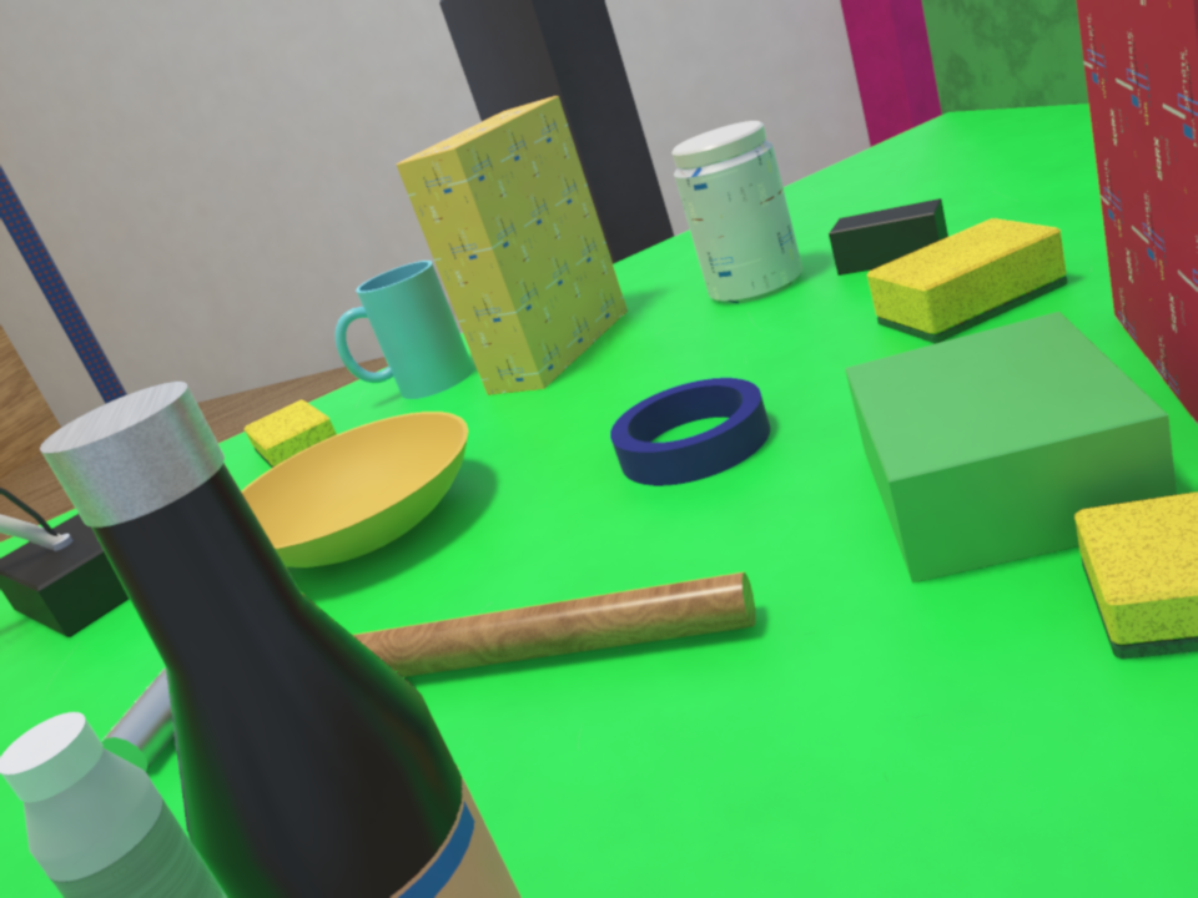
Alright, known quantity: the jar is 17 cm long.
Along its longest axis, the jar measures 17 cm.
